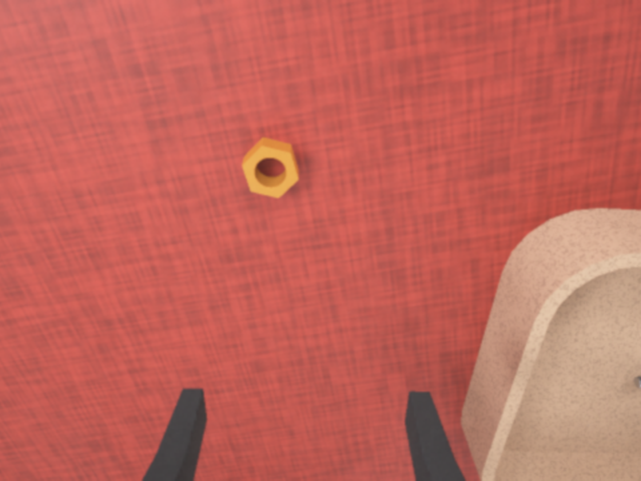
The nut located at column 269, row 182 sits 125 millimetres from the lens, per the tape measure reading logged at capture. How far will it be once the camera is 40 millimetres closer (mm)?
85 millimetres
